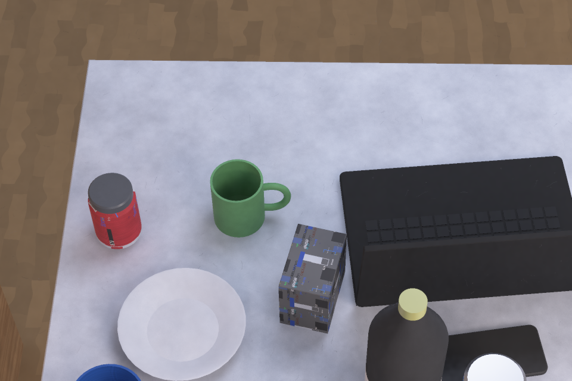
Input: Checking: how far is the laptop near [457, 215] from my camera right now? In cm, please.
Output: 176 centimetres
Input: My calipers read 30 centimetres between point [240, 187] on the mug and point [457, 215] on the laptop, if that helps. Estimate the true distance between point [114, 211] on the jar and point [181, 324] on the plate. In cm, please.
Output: 17 centimetres
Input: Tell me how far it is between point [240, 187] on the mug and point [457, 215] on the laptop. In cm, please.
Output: 30 centimetres
